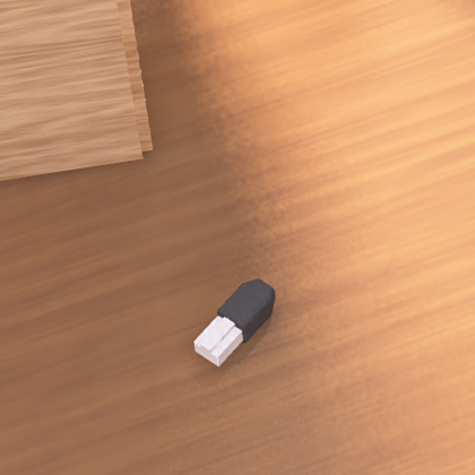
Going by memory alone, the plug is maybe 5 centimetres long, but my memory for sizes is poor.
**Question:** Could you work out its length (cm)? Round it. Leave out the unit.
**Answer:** 4

